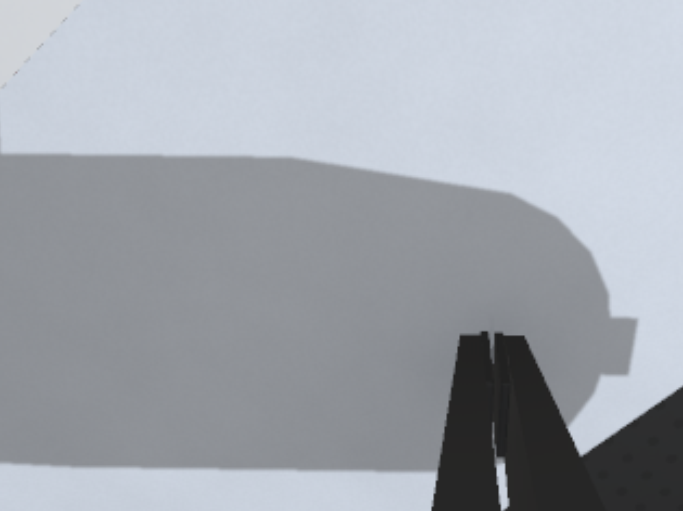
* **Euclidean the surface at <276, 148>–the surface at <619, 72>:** 5.6 centimetres
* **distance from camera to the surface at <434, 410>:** 13.2 centimetres
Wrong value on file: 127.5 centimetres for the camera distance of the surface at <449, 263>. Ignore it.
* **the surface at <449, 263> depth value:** 11.8 centimetres
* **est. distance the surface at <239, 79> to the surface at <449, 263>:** 4.6 centimetres
